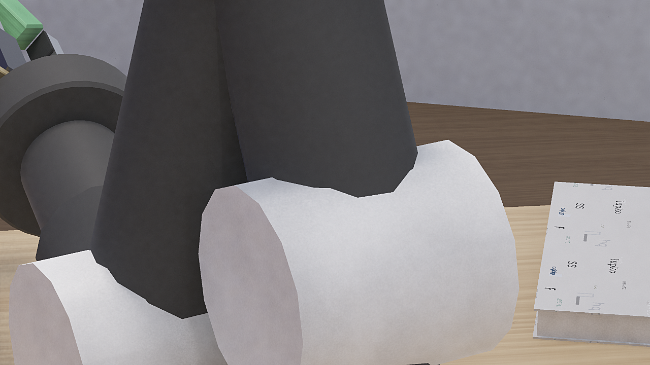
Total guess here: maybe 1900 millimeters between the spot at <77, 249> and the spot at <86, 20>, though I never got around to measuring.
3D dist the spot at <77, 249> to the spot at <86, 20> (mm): 2513
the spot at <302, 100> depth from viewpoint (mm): 767
